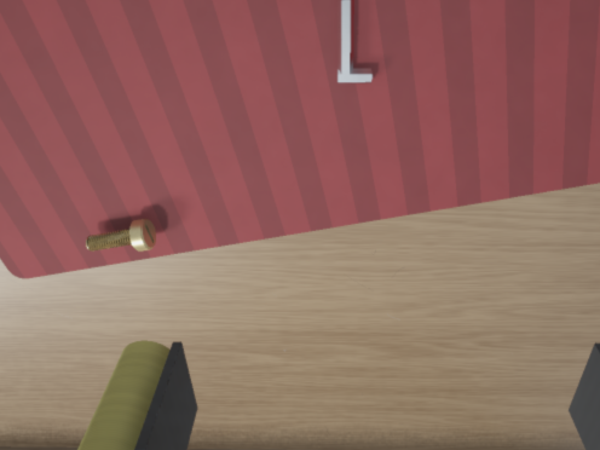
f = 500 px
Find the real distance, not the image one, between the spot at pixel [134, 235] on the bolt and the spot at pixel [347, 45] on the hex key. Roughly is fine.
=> 8 in
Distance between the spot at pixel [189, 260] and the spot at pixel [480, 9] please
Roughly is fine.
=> 11 in
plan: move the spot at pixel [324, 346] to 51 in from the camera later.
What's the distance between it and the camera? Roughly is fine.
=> 17 in
